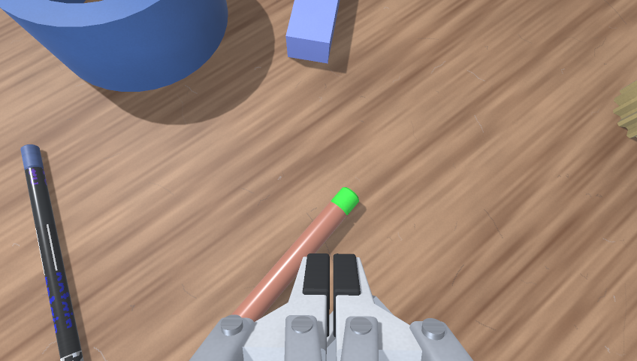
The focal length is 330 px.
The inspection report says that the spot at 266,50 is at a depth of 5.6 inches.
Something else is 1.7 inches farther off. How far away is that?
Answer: 7.3 inches
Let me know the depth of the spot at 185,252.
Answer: 4.6 inches
